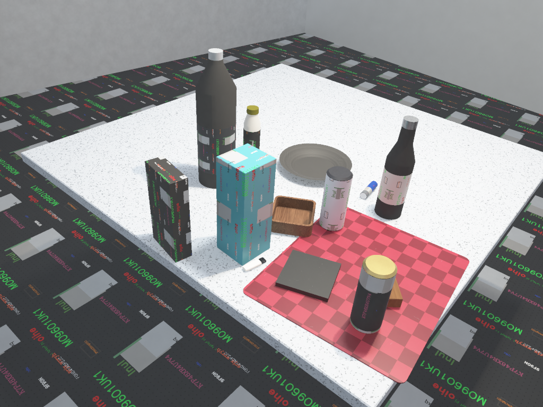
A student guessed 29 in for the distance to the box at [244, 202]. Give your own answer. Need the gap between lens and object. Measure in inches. 31.6 in
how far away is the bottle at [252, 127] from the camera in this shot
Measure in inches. 45.7 in
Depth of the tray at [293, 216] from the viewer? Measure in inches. 40.1 in
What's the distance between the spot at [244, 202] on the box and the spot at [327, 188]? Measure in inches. 8.2 in
